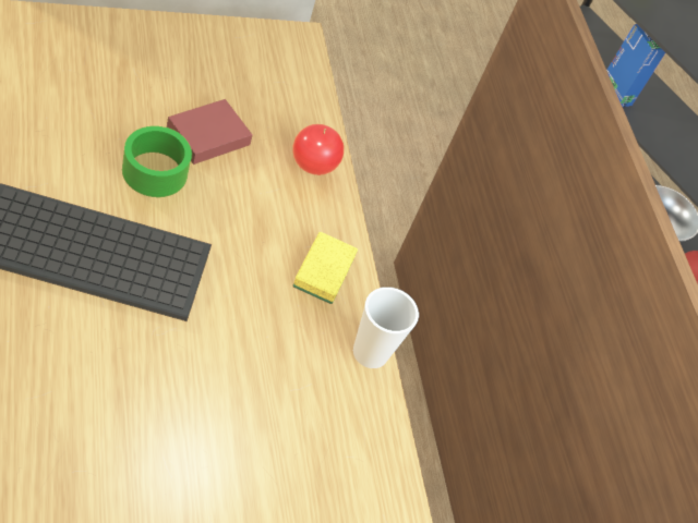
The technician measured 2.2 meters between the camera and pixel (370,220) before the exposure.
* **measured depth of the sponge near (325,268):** 1.3 meters
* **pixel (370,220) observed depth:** 2.2 meters
